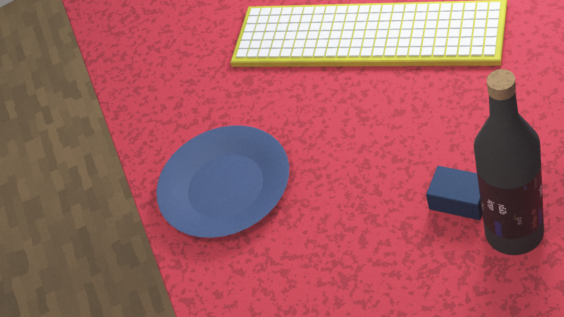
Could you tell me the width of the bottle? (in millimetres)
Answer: 74 millimeters.
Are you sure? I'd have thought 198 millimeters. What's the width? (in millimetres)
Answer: 74 millimeters.
